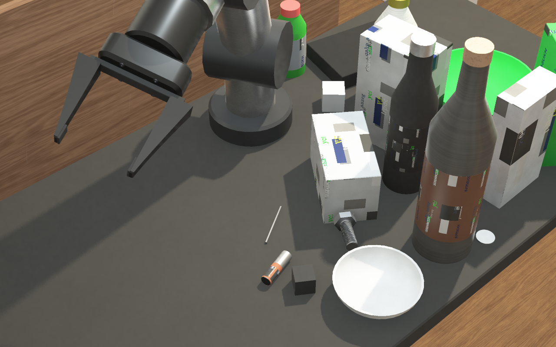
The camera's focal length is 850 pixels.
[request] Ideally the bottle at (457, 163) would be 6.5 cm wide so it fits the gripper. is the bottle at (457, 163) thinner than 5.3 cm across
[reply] nope
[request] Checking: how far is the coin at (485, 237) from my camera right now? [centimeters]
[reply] 108.2
